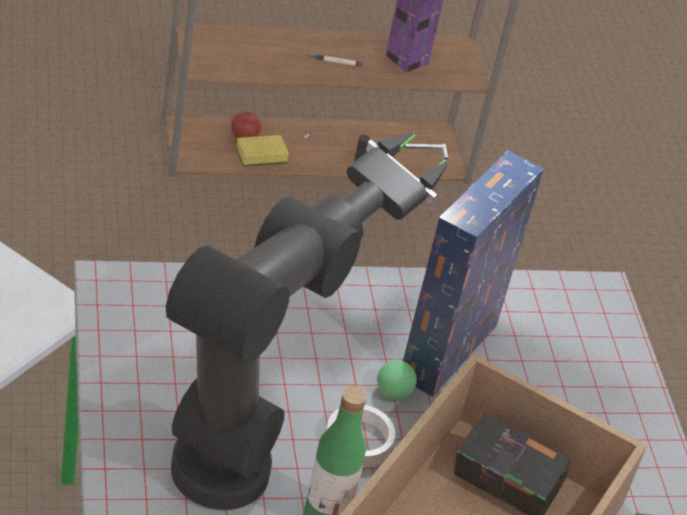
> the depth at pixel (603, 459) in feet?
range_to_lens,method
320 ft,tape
It looks closer to 7.6 ft, so I'd double-check that 320 ft.
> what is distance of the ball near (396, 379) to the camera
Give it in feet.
The camera is 7.9 ft from the ball near (396, 379).
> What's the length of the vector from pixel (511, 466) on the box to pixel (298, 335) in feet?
About 1.3 ft.
